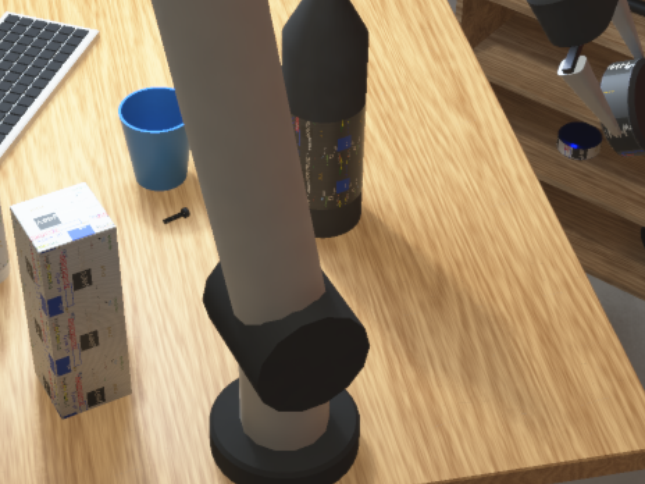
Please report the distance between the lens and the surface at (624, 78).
53.8 inches.

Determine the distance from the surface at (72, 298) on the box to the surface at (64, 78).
22 inches.

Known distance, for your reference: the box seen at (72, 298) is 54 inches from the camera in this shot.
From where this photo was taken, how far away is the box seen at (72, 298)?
54 inches.

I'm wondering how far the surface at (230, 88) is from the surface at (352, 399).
17.1 inches.

